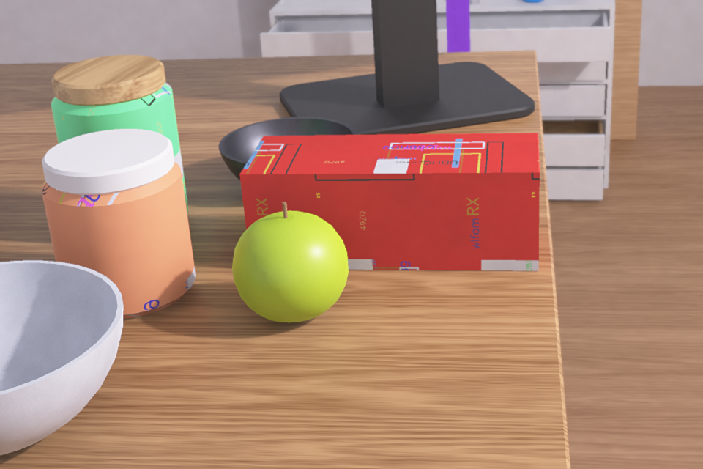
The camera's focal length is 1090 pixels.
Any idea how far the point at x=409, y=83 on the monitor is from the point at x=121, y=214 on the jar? 42.2 cm
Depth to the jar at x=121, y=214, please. 66.9 cm
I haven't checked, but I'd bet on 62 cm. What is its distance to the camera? 66.9 cm
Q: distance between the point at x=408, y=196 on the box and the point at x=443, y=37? 184 cm
